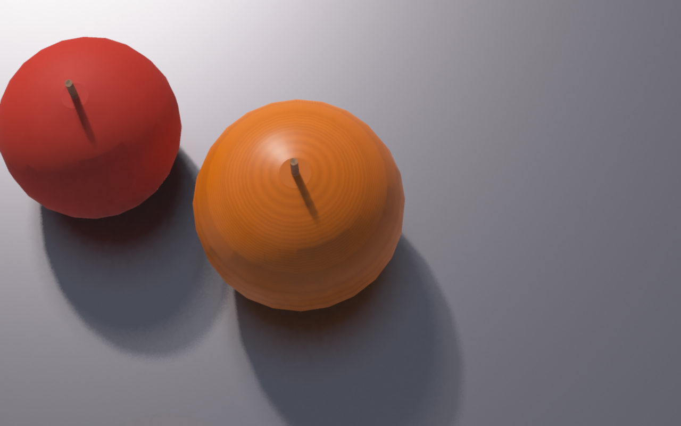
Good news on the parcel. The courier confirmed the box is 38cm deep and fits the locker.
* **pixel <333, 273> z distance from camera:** 46cm
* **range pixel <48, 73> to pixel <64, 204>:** 4cm
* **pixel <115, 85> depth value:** 47cm
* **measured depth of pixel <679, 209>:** 51cm
